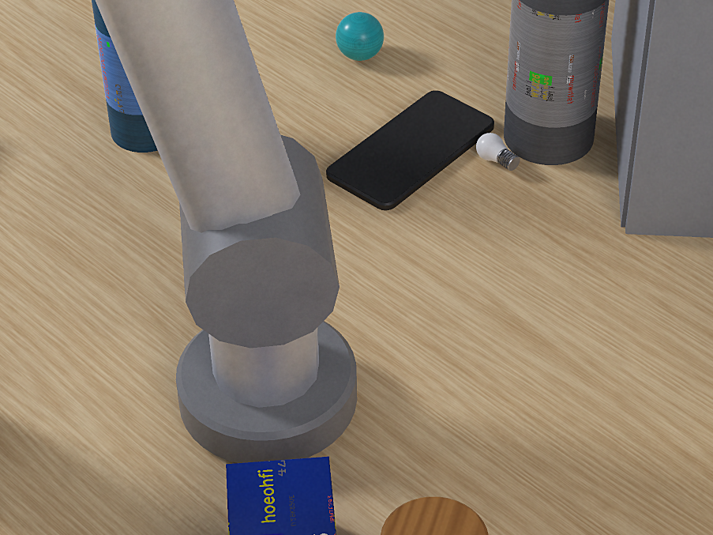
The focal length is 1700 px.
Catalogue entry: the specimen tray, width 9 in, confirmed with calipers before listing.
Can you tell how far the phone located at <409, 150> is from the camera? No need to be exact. 55 in
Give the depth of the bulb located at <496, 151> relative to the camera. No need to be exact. 55 in
